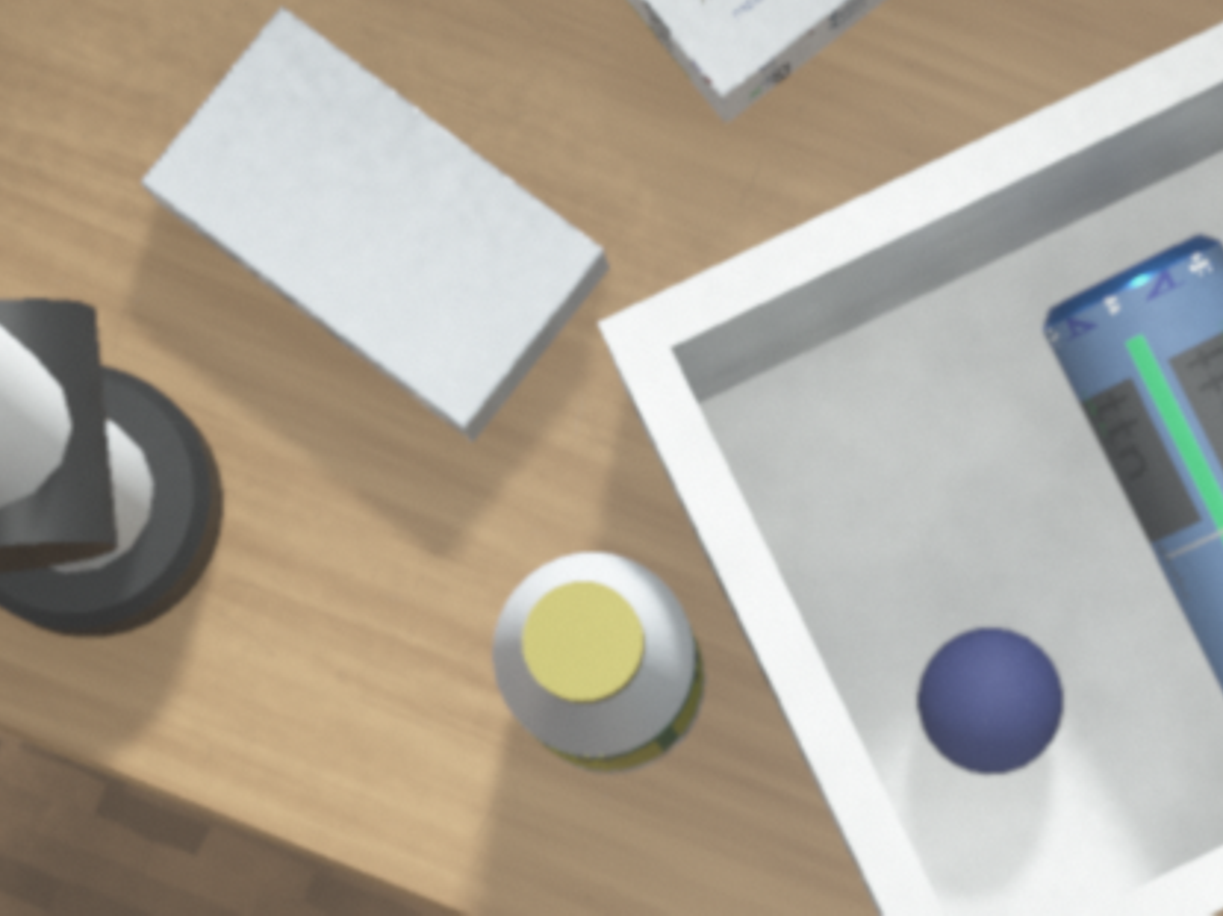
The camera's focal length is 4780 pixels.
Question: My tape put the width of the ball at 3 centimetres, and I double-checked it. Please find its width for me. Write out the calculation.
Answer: Real size = 3.0 cm, as given
So the width is 3.0 cm.
